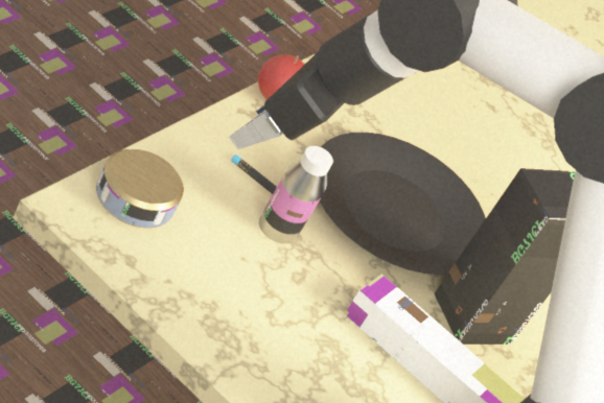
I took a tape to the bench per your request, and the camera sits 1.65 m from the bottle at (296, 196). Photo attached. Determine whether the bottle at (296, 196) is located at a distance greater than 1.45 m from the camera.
Yep.
